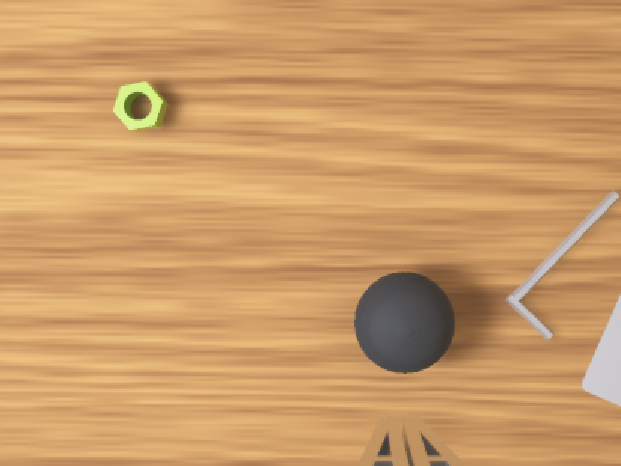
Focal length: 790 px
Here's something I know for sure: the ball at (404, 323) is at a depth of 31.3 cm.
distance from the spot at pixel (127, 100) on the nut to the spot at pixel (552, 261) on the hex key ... 20.2 cm
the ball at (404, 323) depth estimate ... 31.3 cm
